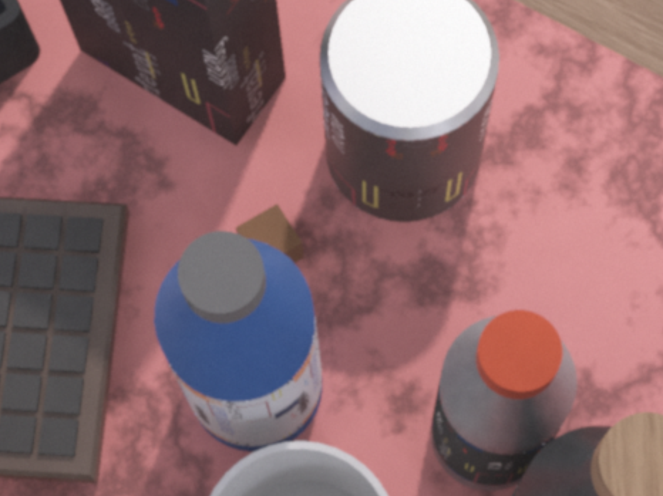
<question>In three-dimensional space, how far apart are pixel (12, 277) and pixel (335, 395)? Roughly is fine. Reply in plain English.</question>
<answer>I'd say 16 cm.</answer>
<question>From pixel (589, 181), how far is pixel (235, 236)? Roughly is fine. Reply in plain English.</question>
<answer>That's roughly 25 cm.</answer>
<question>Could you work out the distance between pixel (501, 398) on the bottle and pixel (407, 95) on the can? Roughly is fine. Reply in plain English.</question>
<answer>About 14 cm apart.</answer>
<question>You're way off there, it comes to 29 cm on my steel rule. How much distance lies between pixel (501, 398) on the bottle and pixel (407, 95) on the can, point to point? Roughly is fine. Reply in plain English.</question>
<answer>29 cm</answer>
